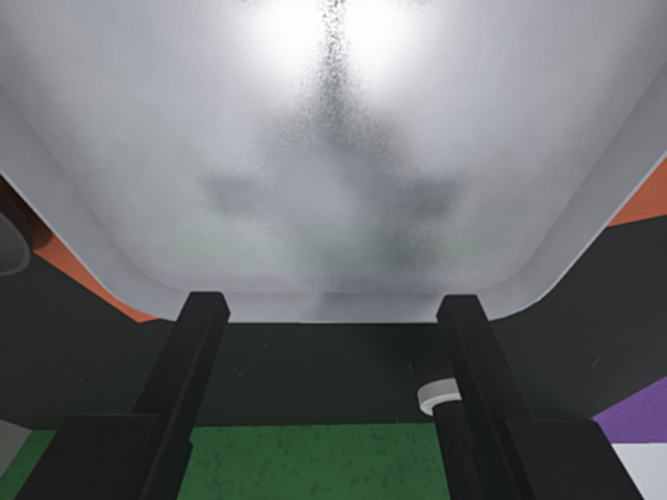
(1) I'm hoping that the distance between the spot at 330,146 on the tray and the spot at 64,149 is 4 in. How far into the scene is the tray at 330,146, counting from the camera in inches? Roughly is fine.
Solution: about 6 in
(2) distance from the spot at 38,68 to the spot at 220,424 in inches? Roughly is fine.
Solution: about 22 in
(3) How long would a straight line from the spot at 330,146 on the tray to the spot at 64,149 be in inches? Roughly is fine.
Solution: about 6 in
